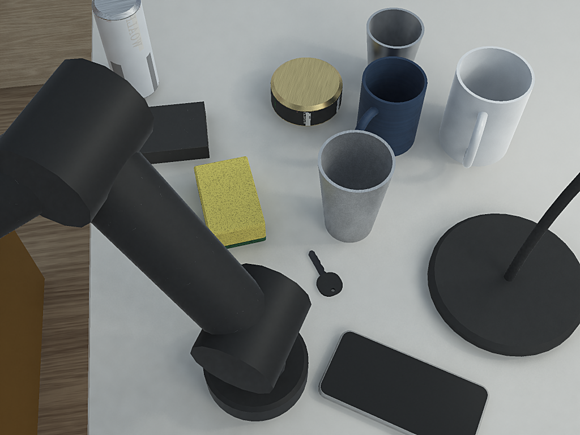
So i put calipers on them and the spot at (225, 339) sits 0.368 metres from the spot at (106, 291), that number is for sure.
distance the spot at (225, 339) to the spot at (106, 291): 0.368 metres
